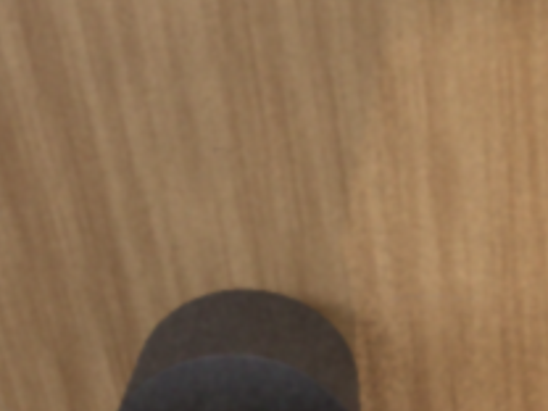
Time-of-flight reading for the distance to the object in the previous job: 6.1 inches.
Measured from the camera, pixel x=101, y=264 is 6 inches away.
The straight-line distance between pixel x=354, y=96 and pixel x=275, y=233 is 1 inch.
